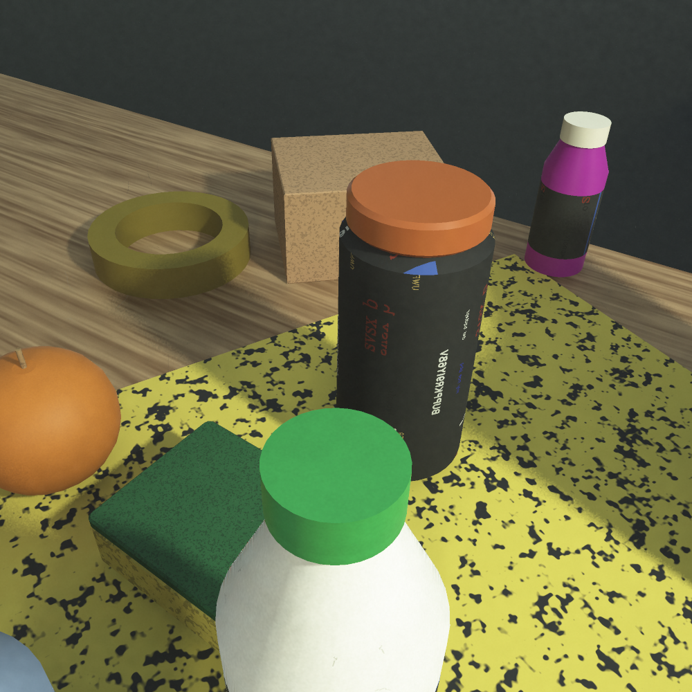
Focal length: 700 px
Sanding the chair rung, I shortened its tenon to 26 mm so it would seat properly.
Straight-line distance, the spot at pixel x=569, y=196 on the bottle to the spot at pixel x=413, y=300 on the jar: 240 mm.
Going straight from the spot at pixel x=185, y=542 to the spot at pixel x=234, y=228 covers 276 mm.
